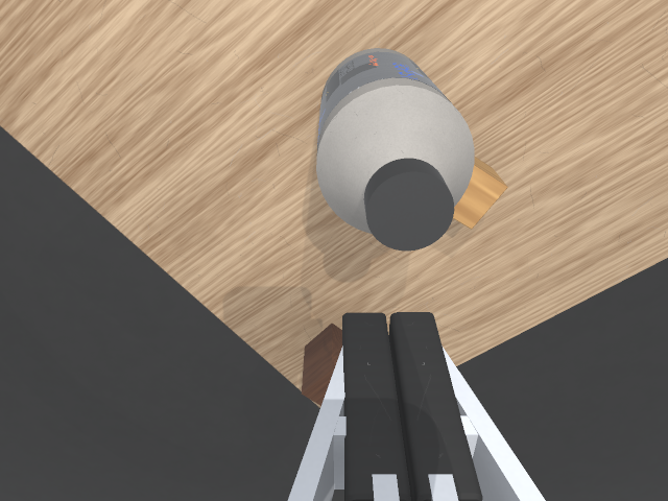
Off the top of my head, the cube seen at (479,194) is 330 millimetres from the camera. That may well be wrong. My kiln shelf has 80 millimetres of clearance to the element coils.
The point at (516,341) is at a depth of 1513 millimetres.
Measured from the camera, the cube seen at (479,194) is 280 millimetres away.
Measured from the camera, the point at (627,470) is 1852 millimetres away.
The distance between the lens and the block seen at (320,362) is 345 millimetres.
